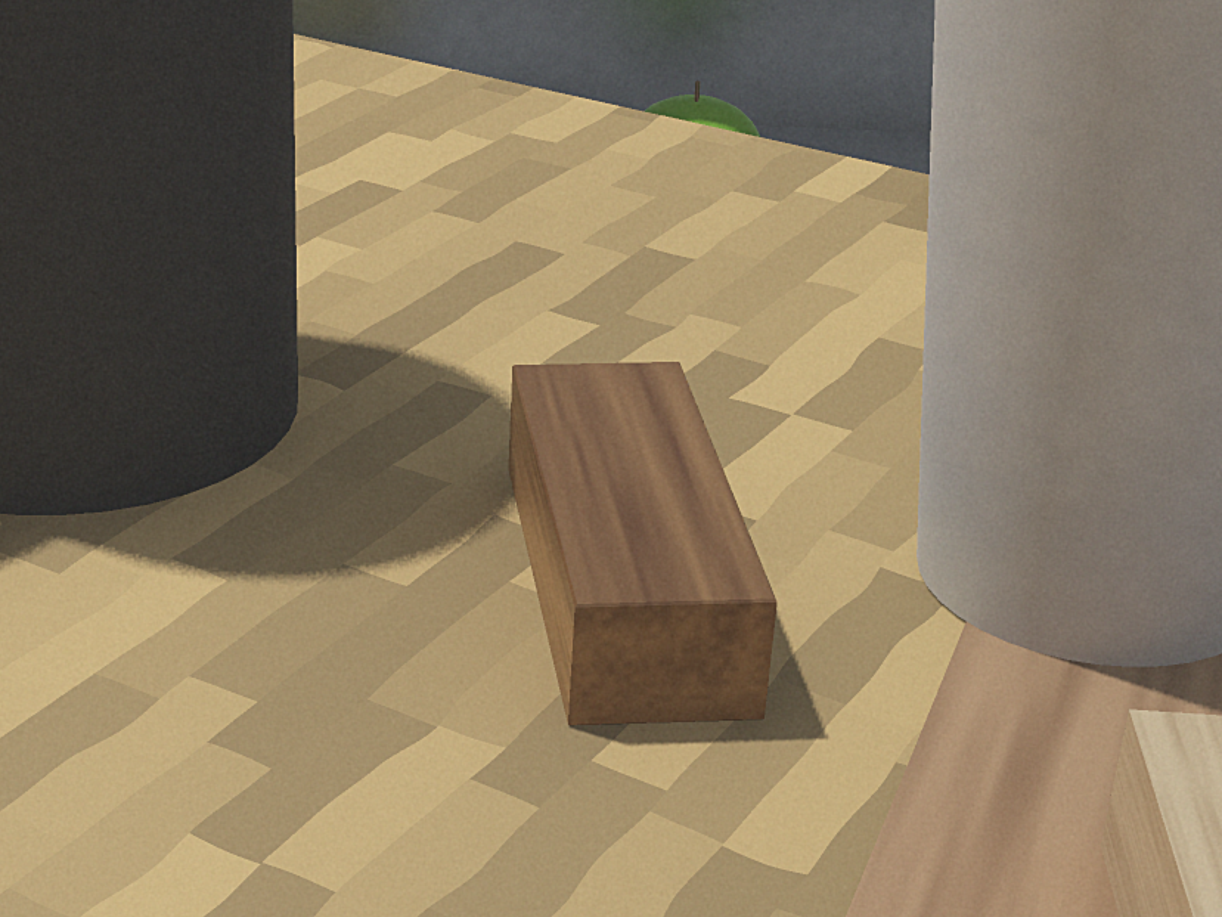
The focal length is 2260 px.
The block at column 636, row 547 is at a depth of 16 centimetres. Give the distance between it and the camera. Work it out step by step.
Distance from the camera = 16.0 cm (from the question)
Answer: 16.0 cm
